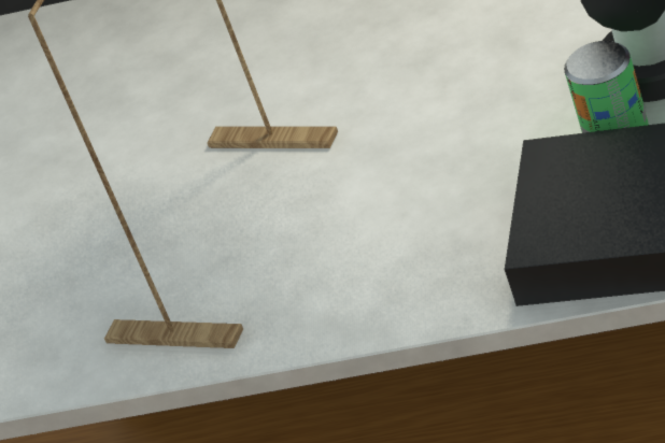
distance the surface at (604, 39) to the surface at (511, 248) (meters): 0.4
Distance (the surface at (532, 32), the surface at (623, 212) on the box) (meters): 0.4
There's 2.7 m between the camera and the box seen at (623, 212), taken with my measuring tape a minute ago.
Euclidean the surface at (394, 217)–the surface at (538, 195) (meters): 0.2
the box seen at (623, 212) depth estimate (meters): 2.7
